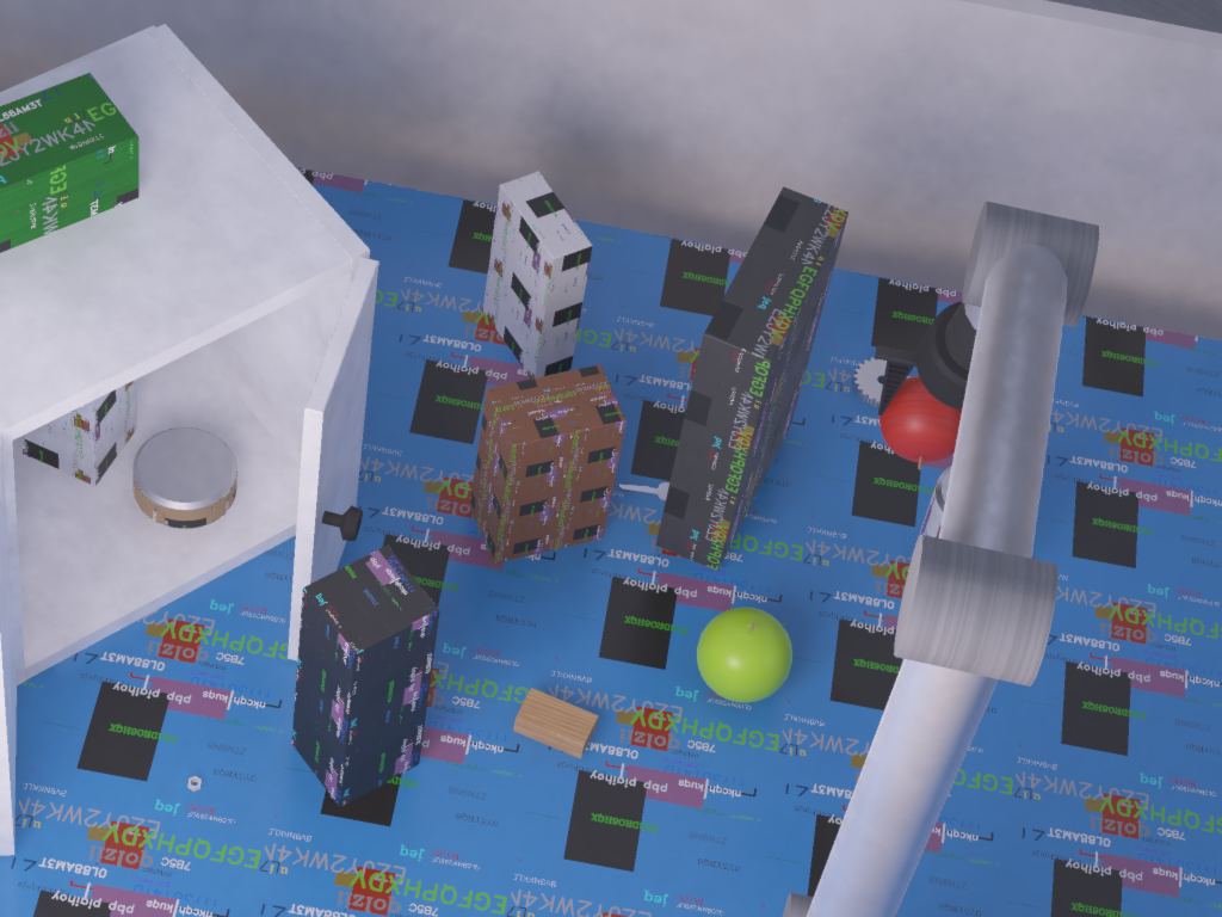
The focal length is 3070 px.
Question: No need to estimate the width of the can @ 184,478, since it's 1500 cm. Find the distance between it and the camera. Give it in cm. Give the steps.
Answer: 1500 cm can't be right, so I'll go by the picture.
Actual size ≈ 8.4 cm
Edges: (133, 478), (236, 478)
Apparent size = 236 - 133 = 103 px
Distance = focal length × actual size / apparent size = 3070 × 8.4 / 103 = 250.4 cm
